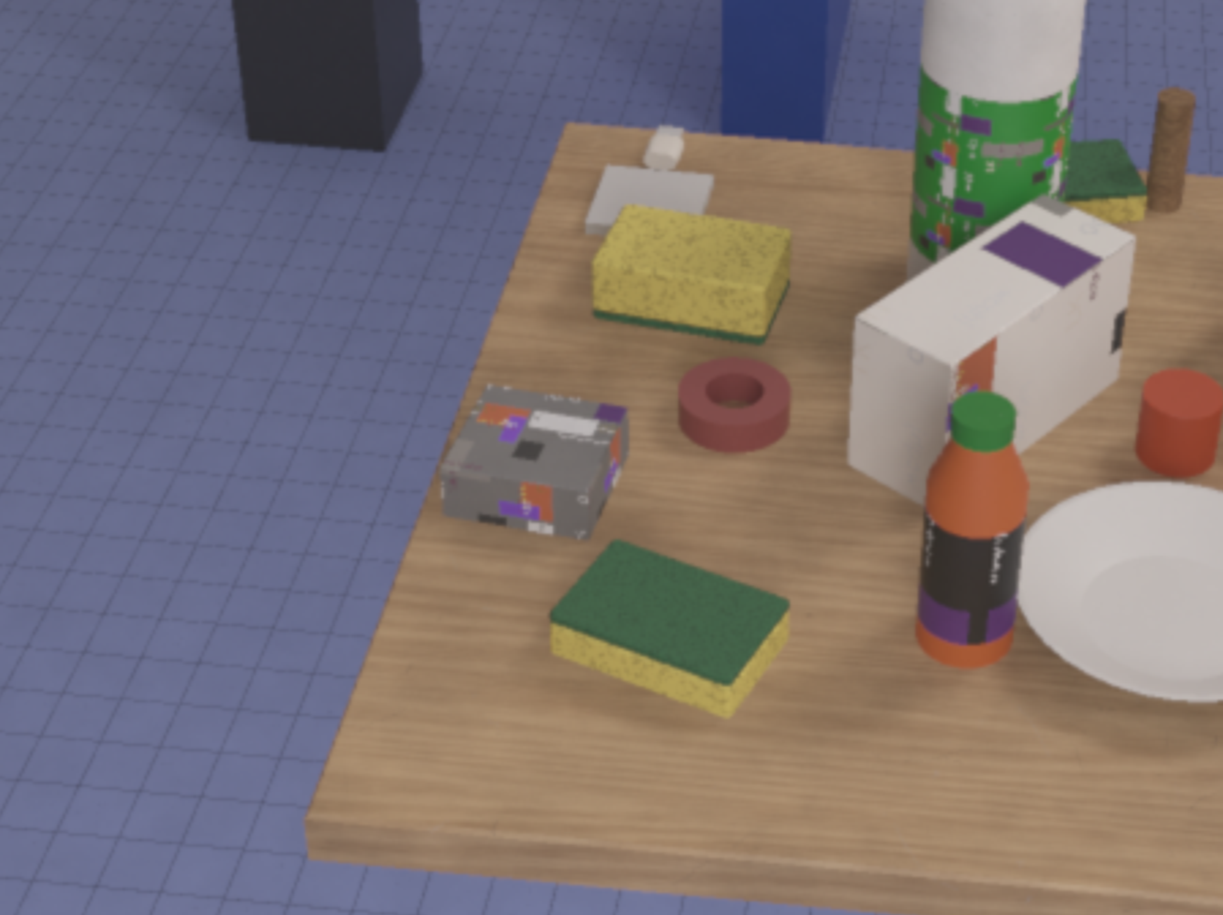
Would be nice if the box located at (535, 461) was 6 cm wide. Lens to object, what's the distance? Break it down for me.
Real size ≈ 8.3 cm
Edges: (454, 448), (615, 475)
Apparent size = sqrt((615 - 454)^2 + (475 - 448)^2) = 163 px
Focal length ≈ 2400 px
Depth = focal length * real size / apparent size = 2400 * 8.3 / 163 = 122.2 cm
